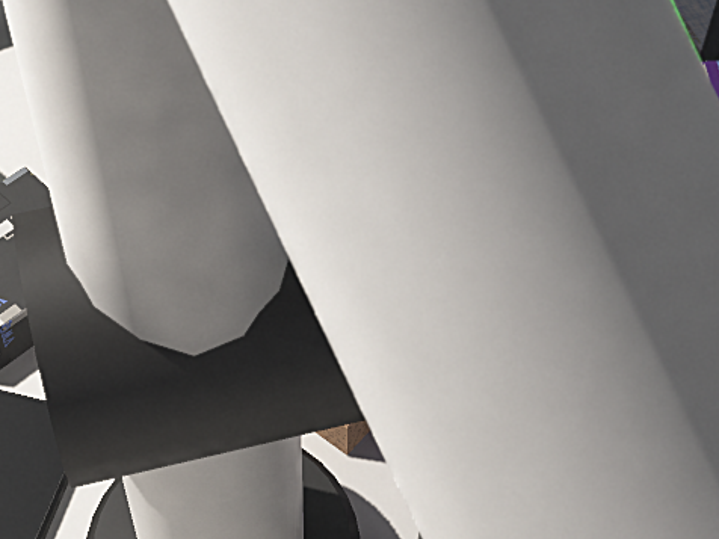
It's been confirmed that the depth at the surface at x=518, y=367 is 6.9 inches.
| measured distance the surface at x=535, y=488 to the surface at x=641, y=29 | 2.4 inches |
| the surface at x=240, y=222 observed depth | 14.1 inches |
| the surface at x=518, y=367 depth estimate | 6.9 inches |
